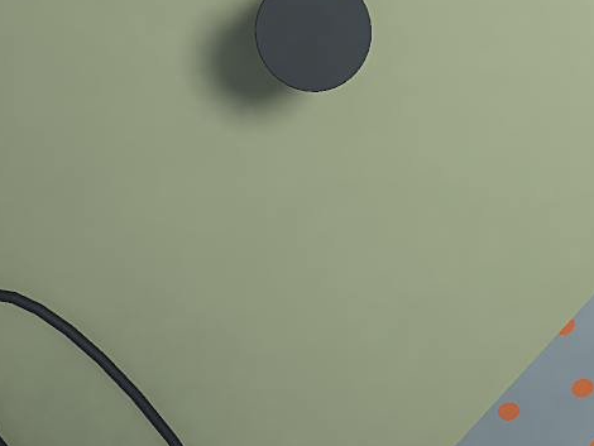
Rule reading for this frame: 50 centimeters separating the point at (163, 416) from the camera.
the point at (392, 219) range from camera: 44 centimeters
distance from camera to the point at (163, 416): 50 centimeters
